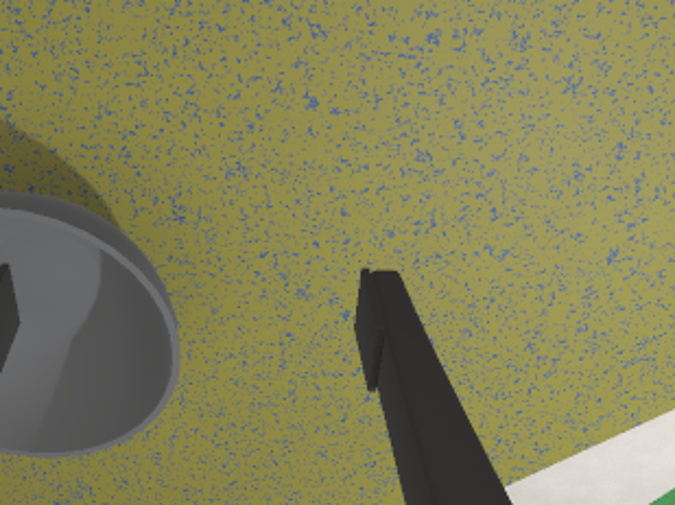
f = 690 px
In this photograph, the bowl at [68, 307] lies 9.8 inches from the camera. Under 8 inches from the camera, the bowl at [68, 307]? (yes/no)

no

